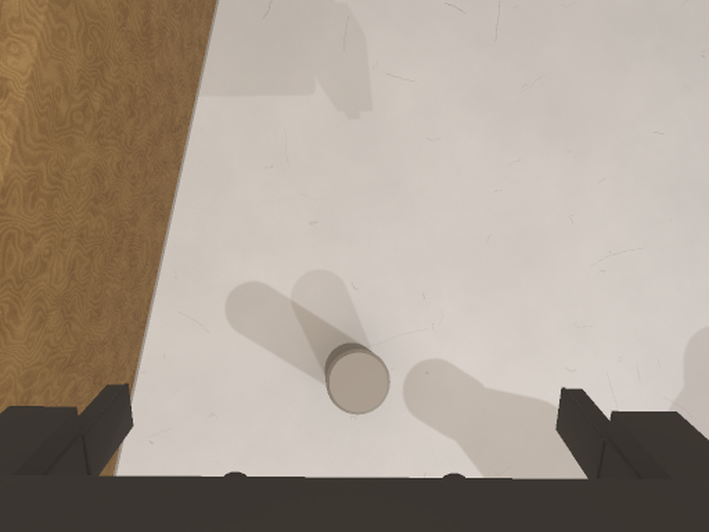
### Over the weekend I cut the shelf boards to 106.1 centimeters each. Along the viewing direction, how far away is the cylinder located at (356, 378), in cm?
Approximately 22.4 centimeters.

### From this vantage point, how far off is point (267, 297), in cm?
Roughly 27.6 centimeters.

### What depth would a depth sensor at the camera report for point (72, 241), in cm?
The camera is 56.1 centimeters from point (72, 241).

